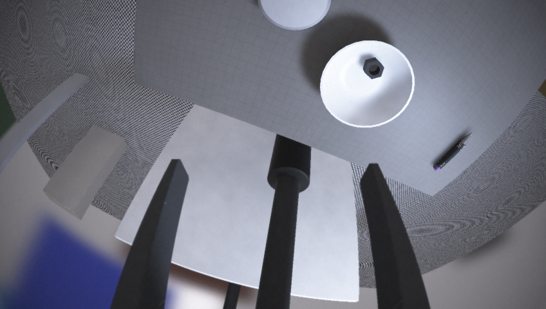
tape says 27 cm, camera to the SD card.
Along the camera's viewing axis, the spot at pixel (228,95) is 35.5 cm out.
